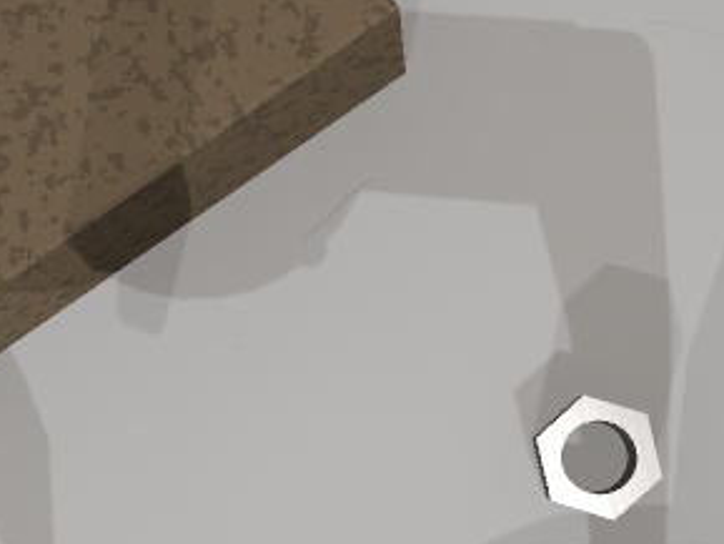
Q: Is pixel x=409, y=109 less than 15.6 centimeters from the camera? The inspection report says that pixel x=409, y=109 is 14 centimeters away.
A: yes
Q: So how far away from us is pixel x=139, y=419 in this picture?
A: roughly 13.6 centimeters
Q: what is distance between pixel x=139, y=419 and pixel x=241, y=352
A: roughly 1.6 centimeters
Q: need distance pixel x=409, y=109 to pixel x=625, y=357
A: roughly 4.1 centimeters
